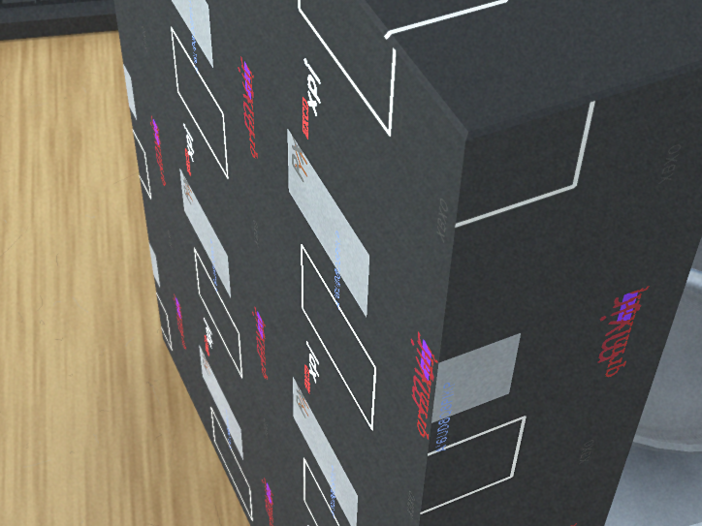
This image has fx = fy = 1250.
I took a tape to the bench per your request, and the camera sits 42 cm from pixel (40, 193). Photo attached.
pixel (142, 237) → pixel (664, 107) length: 28.3 cm
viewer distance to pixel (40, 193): 42 cm
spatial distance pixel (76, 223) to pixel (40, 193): 2 cm
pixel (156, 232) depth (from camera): 33 cm
